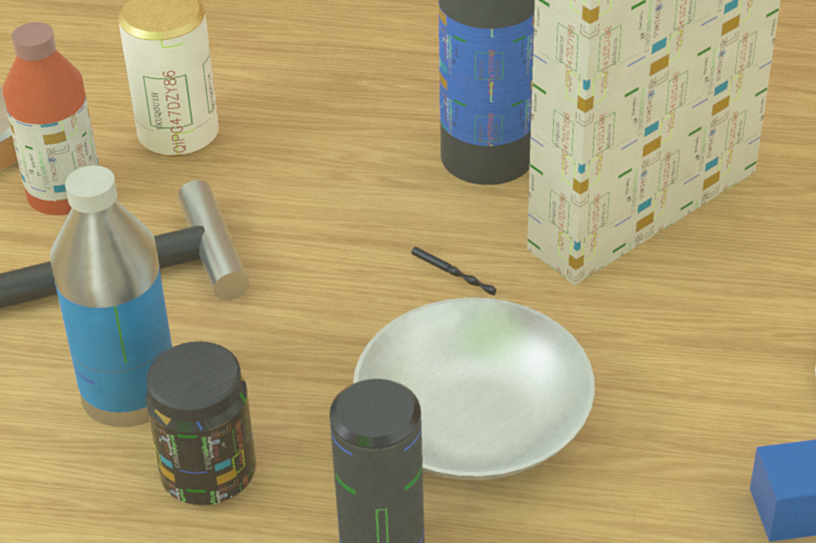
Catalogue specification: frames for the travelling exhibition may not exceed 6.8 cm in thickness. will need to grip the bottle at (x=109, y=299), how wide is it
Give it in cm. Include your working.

Depth ~ 108.4 cm
Opposite edges: (60, 304), (162, 287)
Size in the image = sqrt((162 - 60)**2 + (304 - 287)**2) = 103 px
Focal length ~ 1690 px
True size = depth * size in the image / focal length = 108.4 * 103 / 1690 = 6.6 cm
